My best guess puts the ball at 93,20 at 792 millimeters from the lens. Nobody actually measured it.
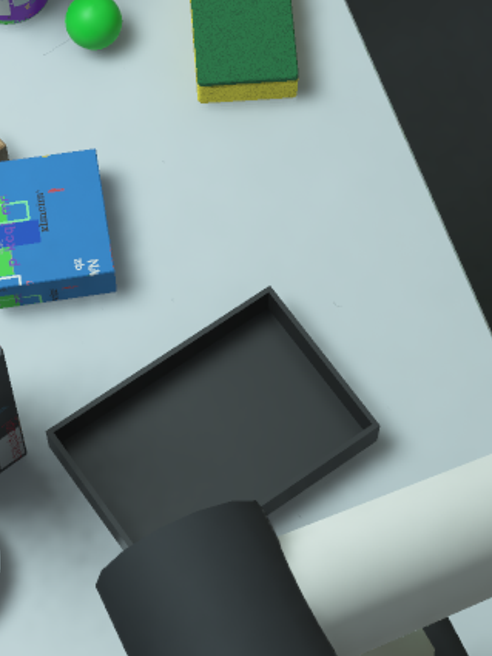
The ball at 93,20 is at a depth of 1562 millimeters.
